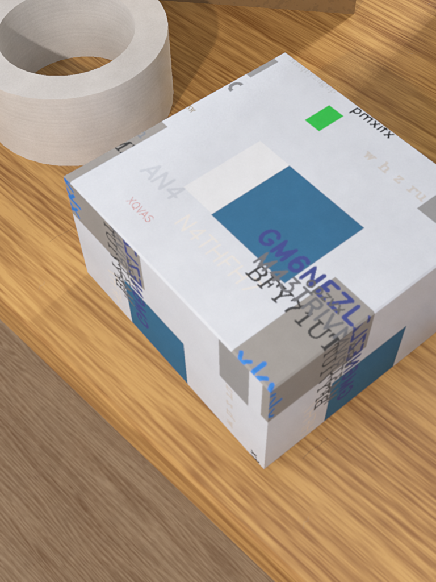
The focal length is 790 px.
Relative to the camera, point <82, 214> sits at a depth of 0.351 meters.
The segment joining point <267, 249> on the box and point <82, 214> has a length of 0.088 meters.
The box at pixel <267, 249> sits 0.317 meters from the camera.
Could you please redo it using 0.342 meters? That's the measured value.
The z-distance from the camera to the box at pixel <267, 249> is 0.342 meters.
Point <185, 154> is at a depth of 0.375 meters.
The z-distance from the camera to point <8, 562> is 1.333 meters.
